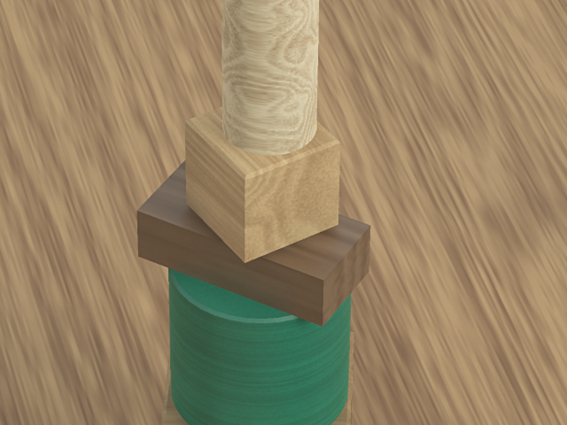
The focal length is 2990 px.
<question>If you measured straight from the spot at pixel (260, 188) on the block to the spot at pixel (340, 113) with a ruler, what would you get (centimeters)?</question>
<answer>29.6cm</answer>
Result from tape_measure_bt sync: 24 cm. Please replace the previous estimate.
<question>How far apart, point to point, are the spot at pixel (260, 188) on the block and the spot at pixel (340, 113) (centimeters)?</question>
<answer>24cm</answer>
